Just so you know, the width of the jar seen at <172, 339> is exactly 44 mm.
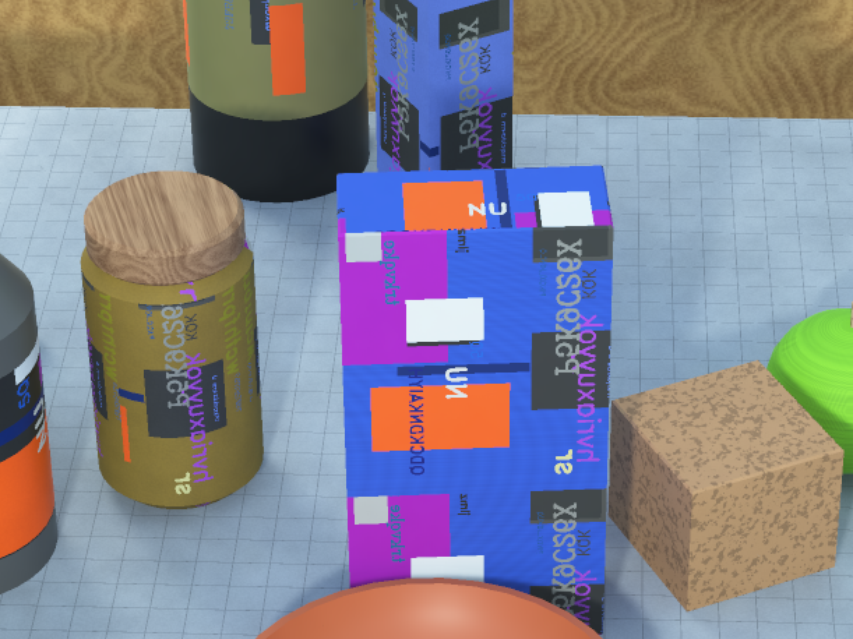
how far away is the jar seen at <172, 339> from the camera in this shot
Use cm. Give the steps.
Physical span = 4.4 cm (as stated)
Edge pixels: (88, 344), (258, 335)
Span in pixels = sqrt((258 - 88)**2 + (344 - 335)**2) = 170 px
Focal length ~ 3090 px
Distance = focal length * physical span / span in pixels = 3090 * 4.4 / 170 = 80.0 cm
